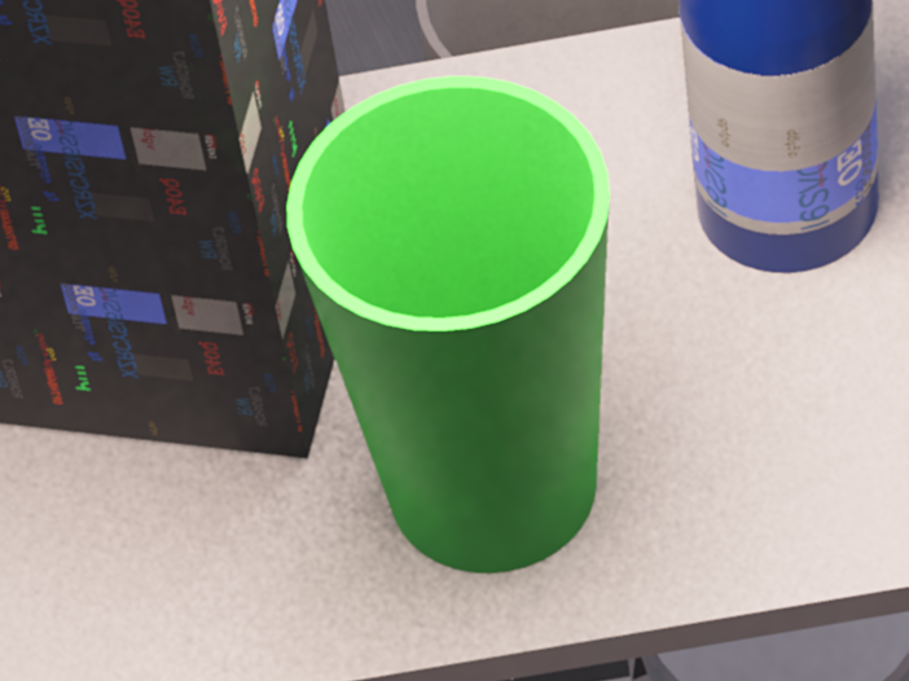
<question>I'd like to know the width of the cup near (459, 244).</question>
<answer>6.1 centimeters</answer>
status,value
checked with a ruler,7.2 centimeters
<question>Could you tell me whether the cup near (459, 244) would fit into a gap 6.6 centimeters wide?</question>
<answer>No</answer>
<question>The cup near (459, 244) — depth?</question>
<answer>115.9 centimeters</answer>
